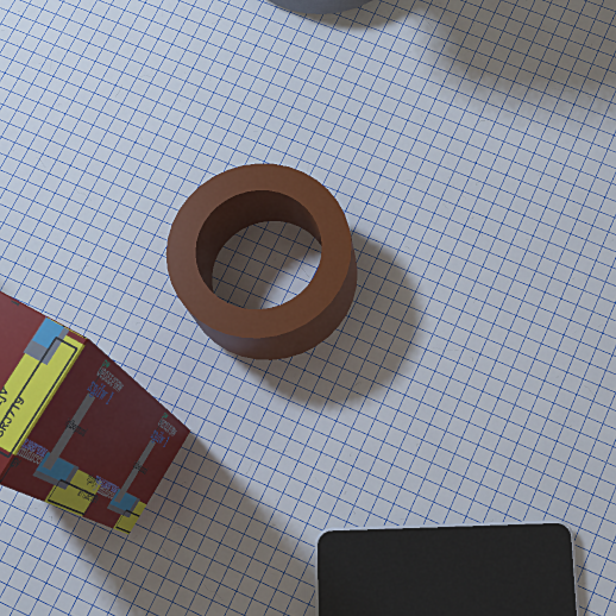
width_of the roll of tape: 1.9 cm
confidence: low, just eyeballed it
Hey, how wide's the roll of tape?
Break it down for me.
Distance ≈ 64.0 cm
Edges: (182, 302), (347, 220)
Span in the image = √((347 - 182)² + (302 - 220)²) = 184 px
Focal length ≈ 1070 px
Actual span = distance × span in the image / focal length = 64.0 × 184 / 1070 = 11.0 cm
